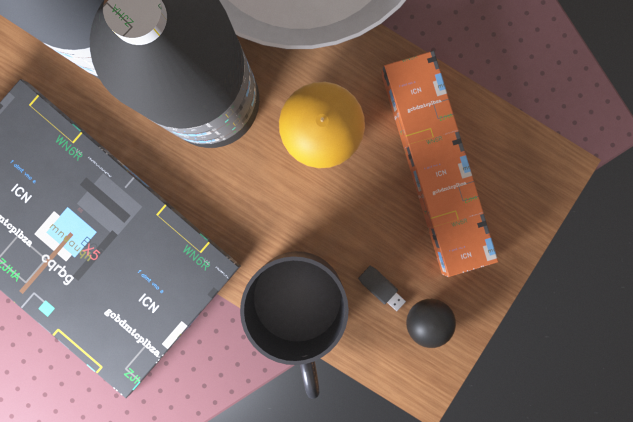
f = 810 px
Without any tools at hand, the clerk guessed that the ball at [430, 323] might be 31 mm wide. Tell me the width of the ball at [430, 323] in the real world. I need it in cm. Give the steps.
Distance ≈ 69.1 cm
Edge pixels: (413, 340), (448, 306)
Span in the image = √((448 − 413)² + (340 − 306)²) = 49 px
Real span = distance × span in the image ÷ focal length = 69.1 × 49 ÷ 810 = 4.2 cm
